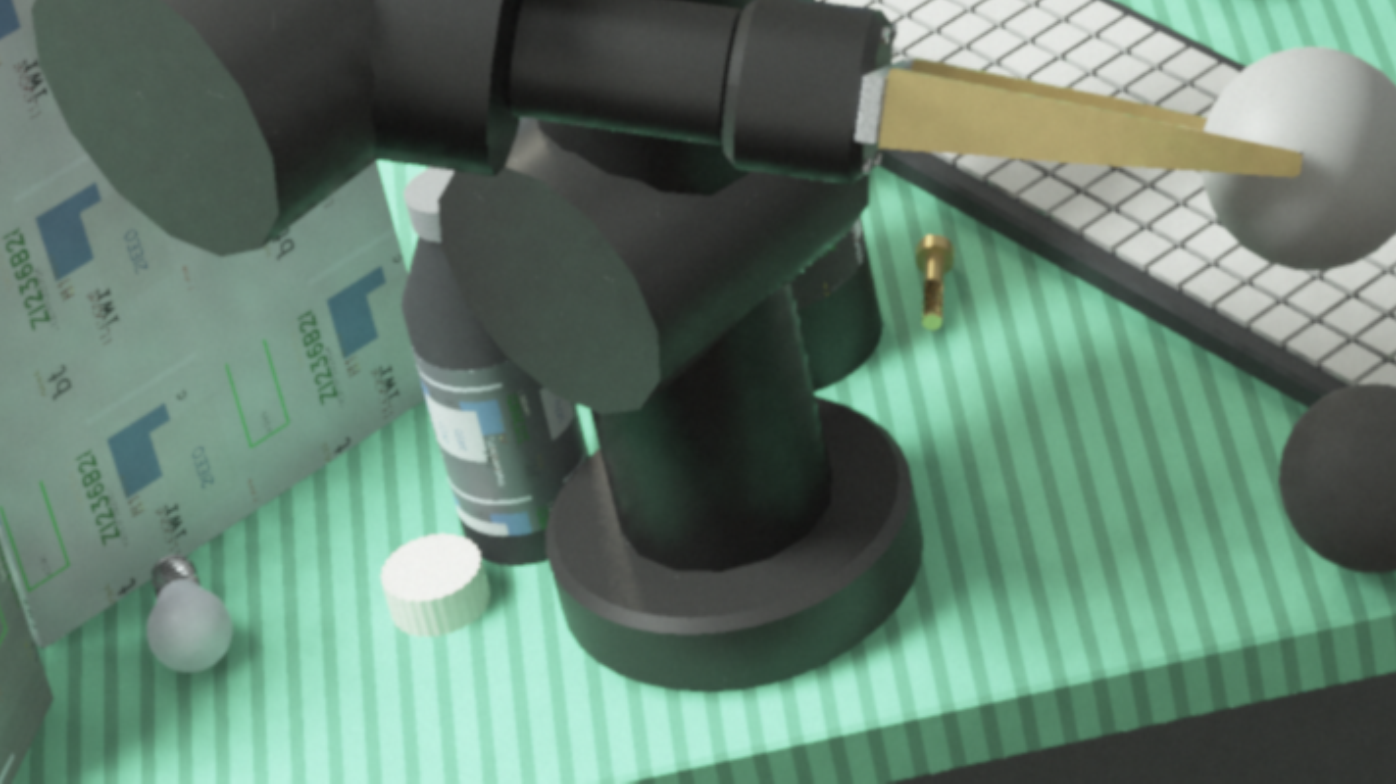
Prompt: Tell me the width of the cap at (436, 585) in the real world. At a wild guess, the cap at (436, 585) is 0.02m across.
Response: 0.04m

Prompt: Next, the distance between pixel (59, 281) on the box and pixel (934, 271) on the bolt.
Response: 0.34m

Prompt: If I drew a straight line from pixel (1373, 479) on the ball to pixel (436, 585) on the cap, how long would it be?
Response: 0.35m

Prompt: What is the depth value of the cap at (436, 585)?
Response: 1.8m

